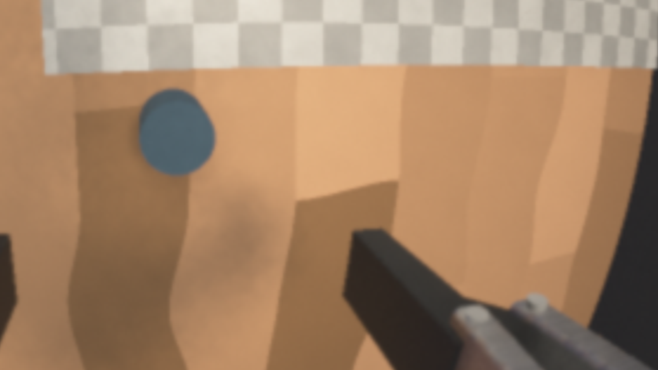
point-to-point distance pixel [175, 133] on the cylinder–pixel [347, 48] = 0.09 m
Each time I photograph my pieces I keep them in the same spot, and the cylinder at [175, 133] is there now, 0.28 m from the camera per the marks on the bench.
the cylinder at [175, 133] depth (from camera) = 0.28 m
